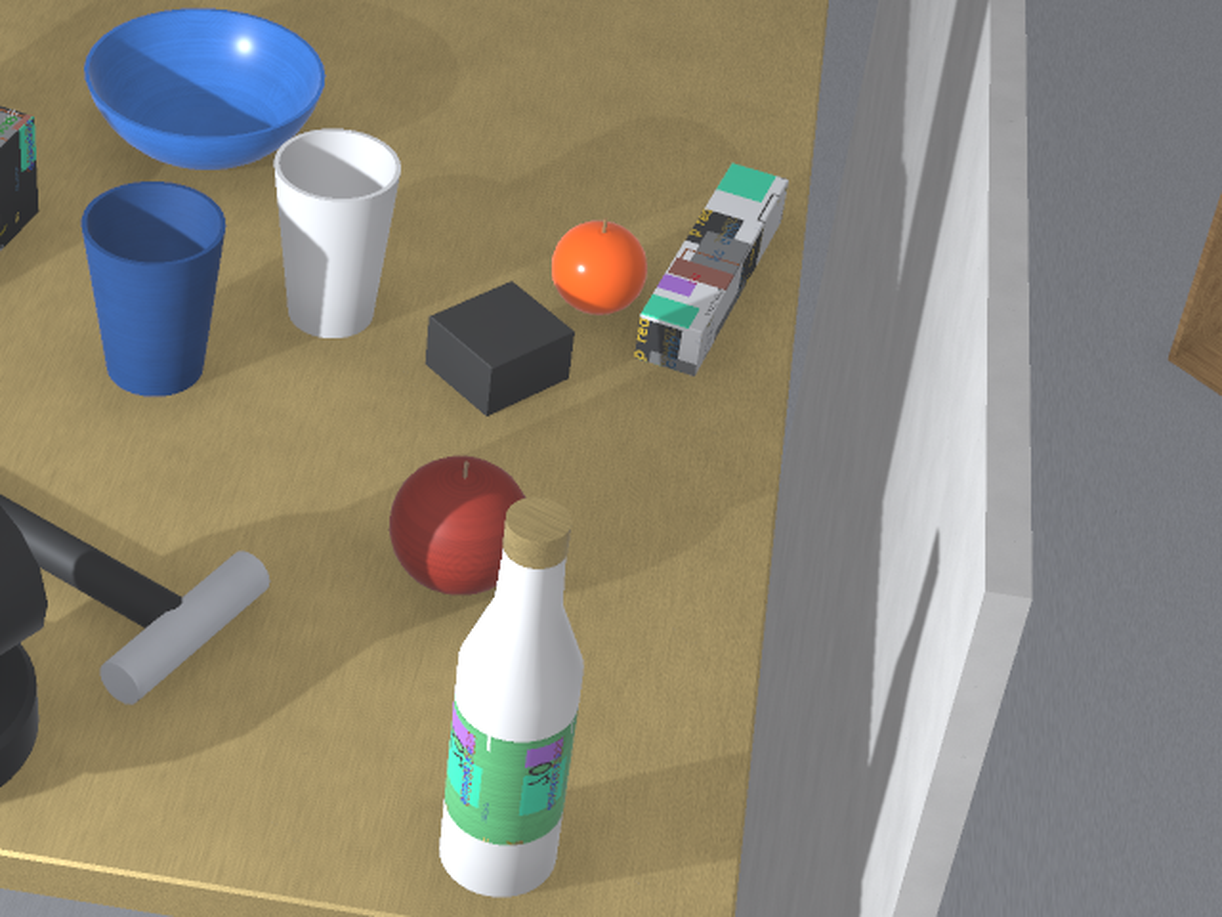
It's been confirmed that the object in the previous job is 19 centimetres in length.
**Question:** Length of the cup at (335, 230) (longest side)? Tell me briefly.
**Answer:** close to 13 centimetres

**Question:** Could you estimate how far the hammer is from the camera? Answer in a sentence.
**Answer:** Its depth is about 139 centimetres.

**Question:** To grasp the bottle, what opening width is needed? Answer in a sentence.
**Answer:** That'd be about 6 centimetres.

